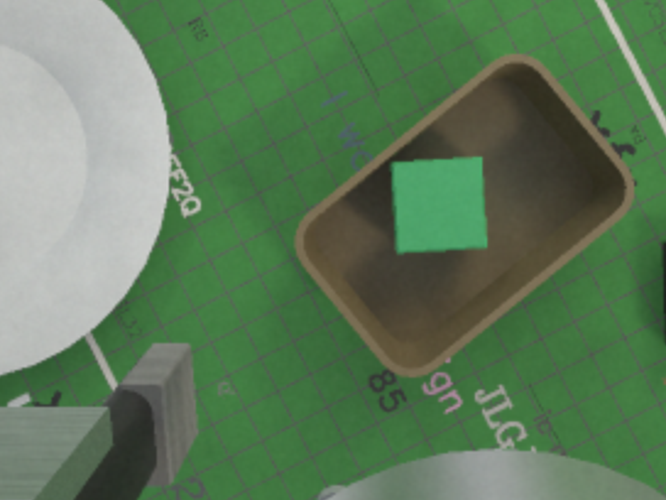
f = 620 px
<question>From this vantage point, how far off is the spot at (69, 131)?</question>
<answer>about 12.2 in</answer>
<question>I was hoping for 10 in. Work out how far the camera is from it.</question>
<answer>about 12.2 in</answer>
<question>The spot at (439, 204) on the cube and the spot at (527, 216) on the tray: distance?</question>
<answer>about 2.4 in</answer>
